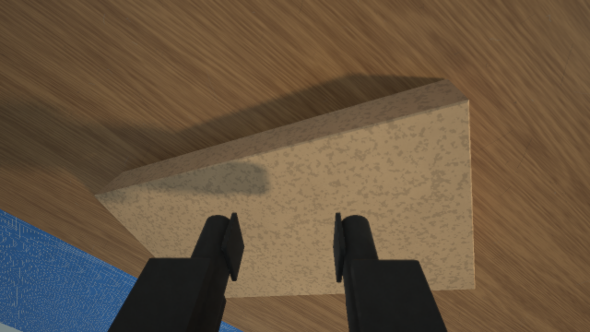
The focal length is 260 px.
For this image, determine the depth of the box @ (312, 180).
Estimated at 14.6 cm.

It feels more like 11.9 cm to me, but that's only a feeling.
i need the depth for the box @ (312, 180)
Somewhere near 14.6 cm.

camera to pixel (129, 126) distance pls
About 18.7 cm.

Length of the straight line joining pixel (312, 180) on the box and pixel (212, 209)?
It comes to 7.6 cm.

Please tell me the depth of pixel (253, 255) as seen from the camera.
That's 19.8 cm.

